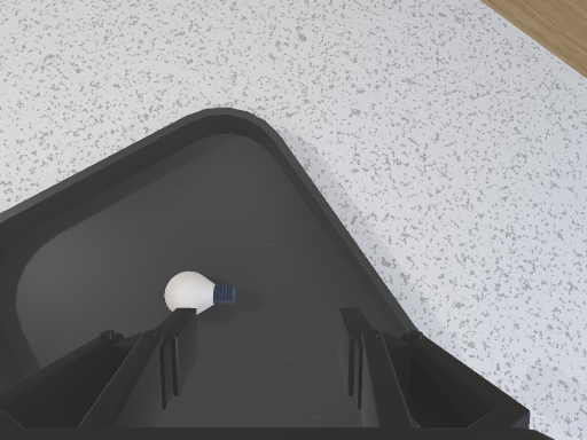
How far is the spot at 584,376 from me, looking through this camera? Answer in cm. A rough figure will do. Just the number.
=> 28
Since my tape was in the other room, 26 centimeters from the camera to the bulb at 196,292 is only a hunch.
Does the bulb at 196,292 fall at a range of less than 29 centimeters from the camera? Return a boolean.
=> True
